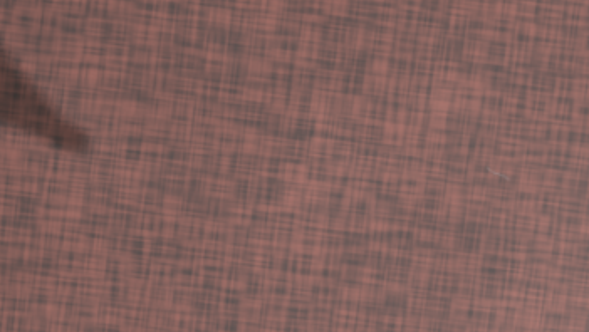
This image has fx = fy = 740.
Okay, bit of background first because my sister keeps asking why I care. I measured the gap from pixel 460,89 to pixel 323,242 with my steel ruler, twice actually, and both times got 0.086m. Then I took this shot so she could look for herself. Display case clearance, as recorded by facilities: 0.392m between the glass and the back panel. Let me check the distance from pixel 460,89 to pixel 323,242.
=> 0.086m
